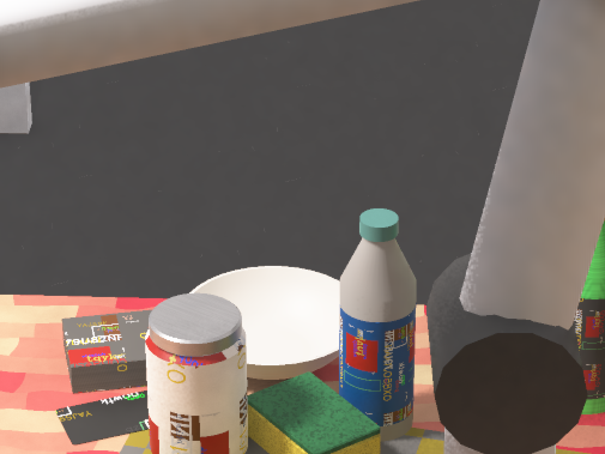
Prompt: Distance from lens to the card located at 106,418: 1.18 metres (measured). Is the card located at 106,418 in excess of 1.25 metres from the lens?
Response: no

